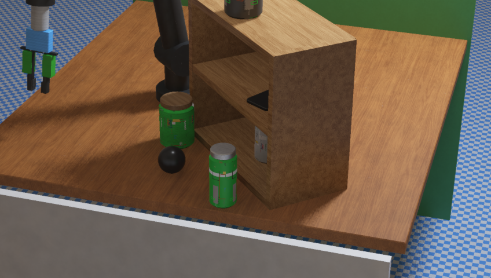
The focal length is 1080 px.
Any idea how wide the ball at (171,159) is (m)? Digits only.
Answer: 0.06
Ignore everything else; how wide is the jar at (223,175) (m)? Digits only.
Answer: 0.06
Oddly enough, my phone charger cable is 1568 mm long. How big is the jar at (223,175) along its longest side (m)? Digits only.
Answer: 0.14
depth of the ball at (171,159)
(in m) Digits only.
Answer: 2.46
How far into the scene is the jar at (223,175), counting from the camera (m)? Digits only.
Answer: 2.32
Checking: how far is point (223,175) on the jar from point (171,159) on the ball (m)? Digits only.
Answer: 0.19
